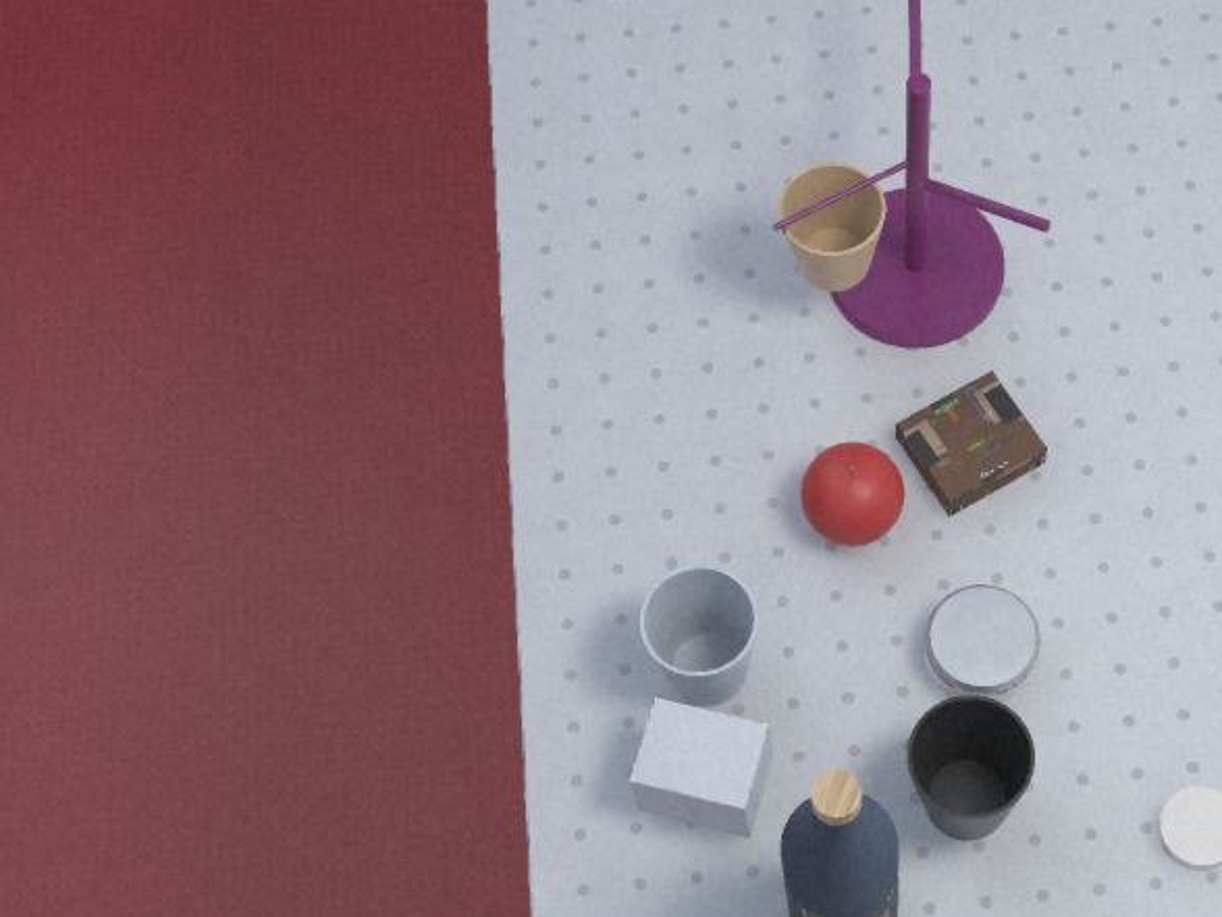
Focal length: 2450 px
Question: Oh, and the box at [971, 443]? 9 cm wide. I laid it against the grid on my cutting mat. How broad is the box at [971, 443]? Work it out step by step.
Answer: True span ≈ 9.0 cm, as given
Answer: 9.0 cm
